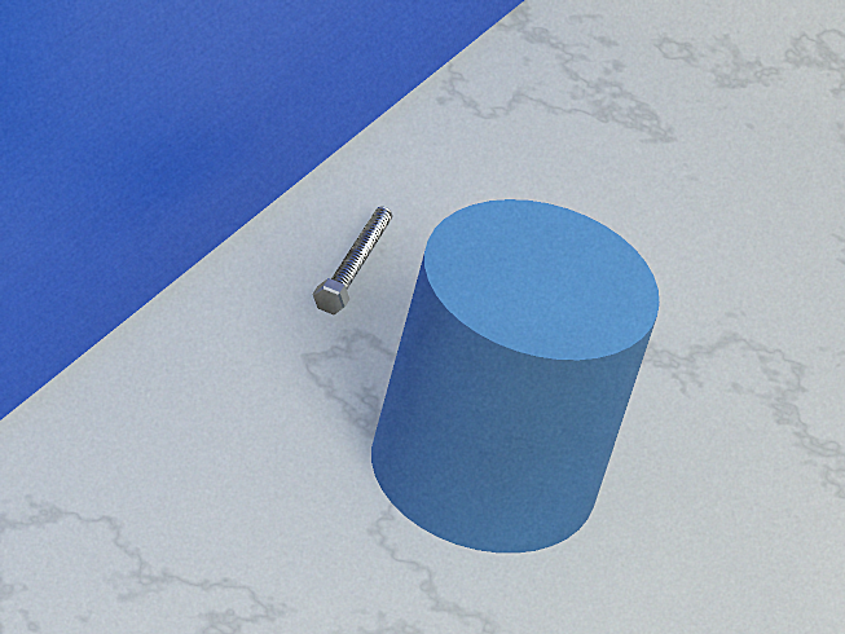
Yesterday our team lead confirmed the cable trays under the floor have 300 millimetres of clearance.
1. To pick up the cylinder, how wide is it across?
45 millimetres
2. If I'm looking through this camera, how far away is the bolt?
762 millimetres
